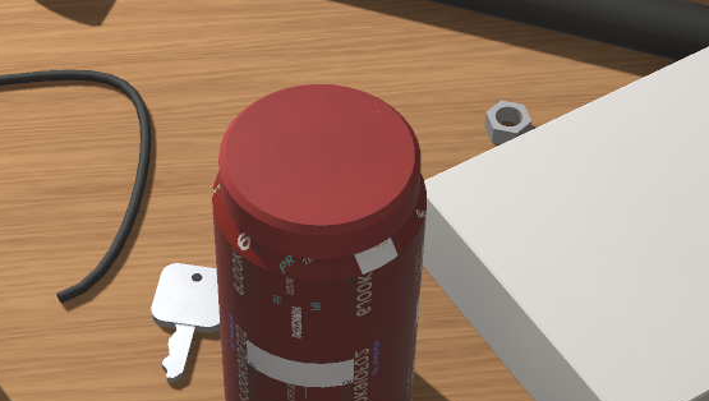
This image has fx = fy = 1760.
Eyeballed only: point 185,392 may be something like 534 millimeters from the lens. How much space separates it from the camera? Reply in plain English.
622 millimeters.
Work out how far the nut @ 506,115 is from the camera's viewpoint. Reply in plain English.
The depth is 707 millimeters.
